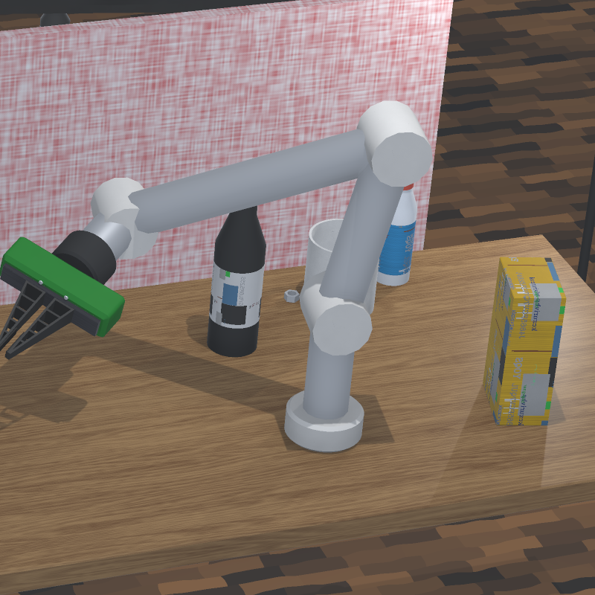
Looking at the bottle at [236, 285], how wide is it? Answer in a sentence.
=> The width across the bottle at [236, 285] works out to 0.06 m.
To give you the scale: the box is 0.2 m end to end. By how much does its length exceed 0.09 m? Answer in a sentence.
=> Going by the figure you gave, it's 0.11 m.
